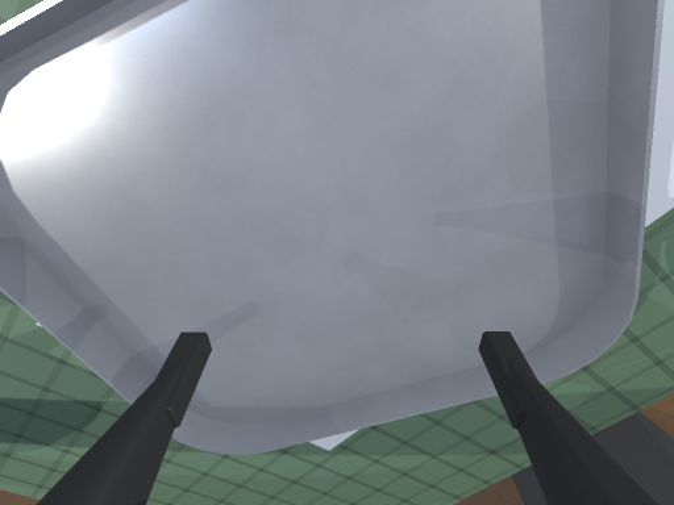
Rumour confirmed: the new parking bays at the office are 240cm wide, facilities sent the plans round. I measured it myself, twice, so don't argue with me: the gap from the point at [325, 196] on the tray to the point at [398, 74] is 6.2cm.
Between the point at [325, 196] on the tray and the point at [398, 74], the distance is 6.2cm.
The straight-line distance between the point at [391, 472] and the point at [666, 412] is 159.4cm.
